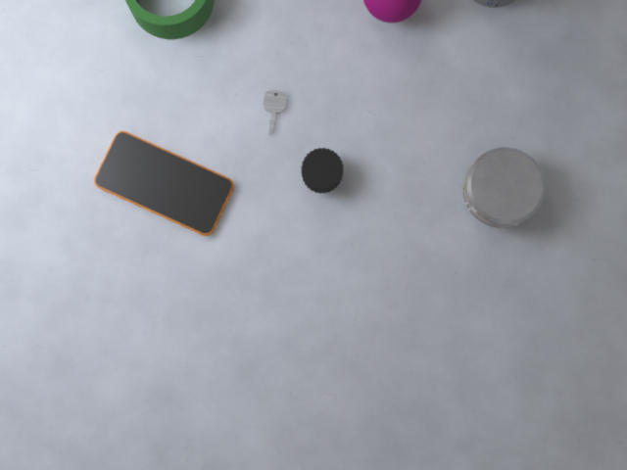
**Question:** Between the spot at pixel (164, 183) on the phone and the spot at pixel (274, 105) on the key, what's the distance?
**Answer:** approximately 0.151 meters

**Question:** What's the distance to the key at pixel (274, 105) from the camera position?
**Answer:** approximately 1.076 meters

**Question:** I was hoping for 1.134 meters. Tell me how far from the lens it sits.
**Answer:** approximately 1.076 meters

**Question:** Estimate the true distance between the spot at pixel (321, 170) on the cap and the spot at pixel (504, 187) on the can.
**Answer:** approximately 0.196 meters

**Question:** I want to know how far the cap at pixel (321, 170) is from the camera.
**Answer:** approximately 1.042 meters

